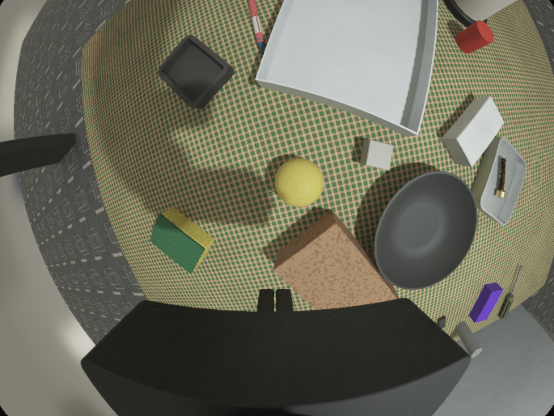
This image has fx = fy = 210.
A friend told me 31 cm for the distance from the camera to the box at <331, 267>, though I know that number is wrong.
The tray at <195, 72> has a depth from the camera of 24.6 cm.
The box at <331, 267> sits 24.2 cm from the camera.
